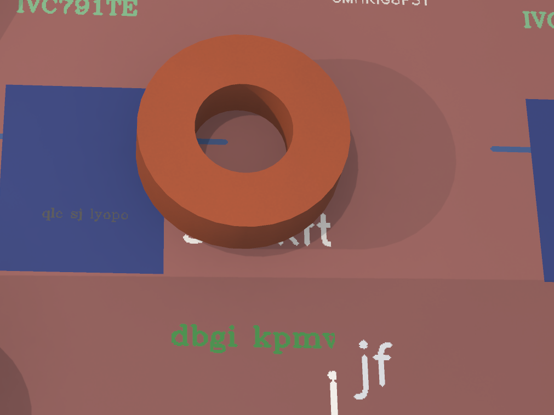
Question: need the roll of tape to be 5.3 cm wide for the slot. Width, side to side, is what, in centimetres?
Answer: 6.9

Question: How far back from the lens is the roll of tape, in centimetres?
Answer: 46.6

